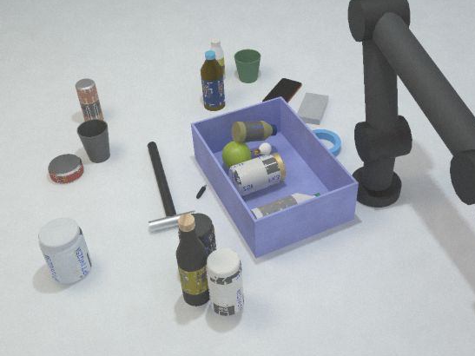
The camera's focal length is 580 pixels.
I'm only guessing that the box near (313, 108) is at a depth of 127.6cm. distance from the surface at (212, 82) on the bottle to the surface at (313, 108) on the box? 30cm
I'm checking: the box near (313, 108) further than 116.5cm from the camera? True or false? True
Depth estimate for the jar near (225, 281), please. 111.4cm
